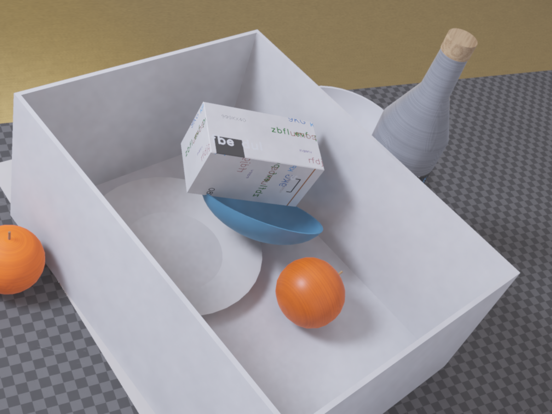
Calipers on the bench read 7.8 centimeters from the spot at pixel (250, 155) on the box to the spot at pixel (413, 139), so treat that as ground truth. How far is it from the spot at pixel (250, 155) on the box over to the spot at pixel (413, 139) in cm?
7.8
